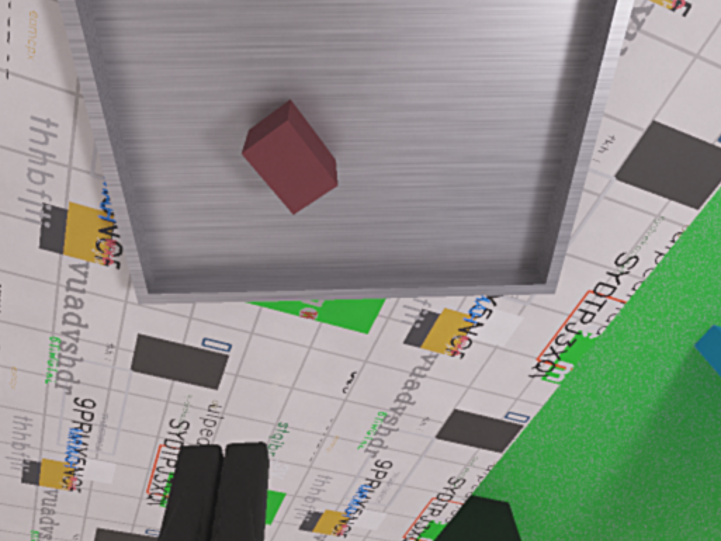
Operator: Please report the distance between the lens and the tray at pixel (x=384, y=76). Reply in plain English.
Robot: It's roughly 27.3 centimeters from the lens.
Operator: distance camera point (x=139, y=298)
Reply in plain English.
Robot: Estimated at 31.5 centimeters.
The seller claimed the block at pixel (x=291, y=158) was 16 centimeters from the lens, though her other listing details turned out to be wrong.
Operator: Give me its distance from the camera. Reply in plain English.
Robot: Estimated at 25.8 centimeters.
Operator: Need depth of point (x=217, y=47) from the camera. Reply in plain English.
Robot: 25.9 centimeters or so.
